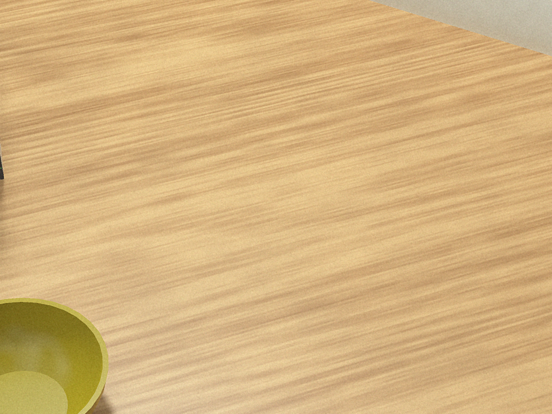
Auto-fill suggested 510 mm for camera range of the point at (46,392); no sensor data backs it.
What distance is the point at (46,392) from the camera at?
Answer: 698 mm
